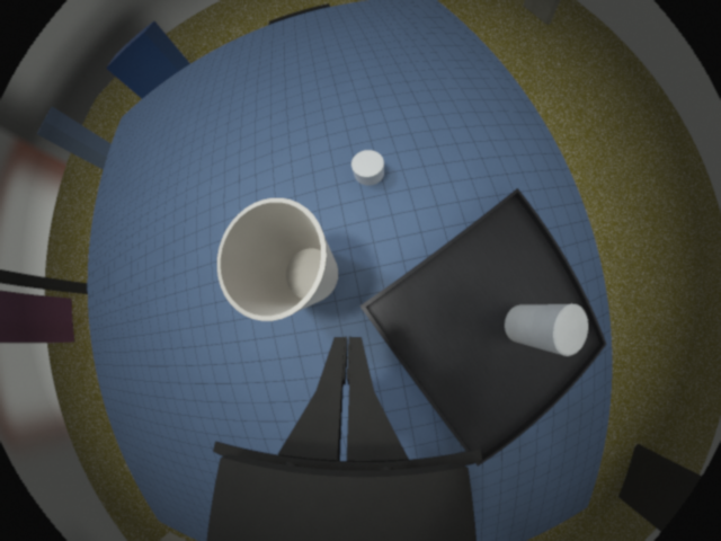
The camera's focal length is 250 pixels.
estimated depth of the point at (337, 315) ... 0.247 metres
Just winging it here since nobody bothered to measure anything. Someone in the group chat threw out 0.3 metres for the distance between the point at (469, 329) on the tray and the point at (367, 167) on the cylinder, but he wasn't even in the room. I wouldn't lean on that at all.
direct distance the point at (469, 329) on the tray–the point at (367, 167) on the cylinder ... 0.196 metres
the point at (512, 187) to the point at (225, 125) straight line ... 0.417 metres
